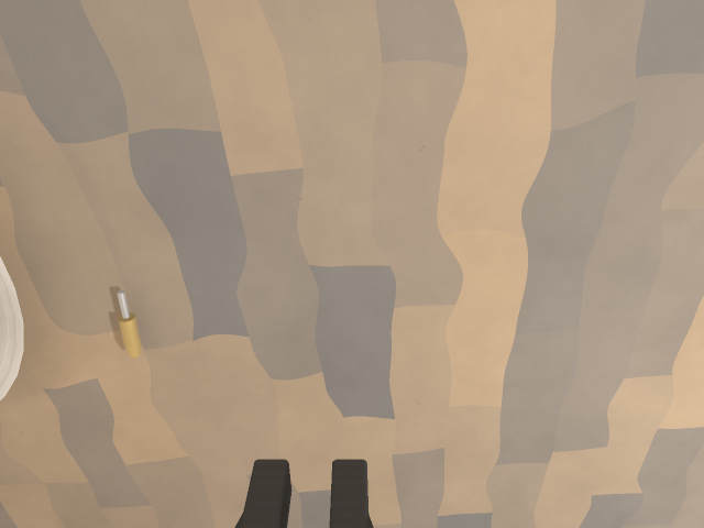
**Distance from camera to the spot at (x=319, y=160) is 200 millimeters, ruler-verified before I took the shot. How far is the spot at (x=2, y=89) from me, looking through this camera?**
The range from the camera to the spot at (x=2, y=89) is 183 millimeters.

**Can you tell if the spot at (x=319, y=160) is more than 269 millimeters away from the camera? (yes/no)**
No

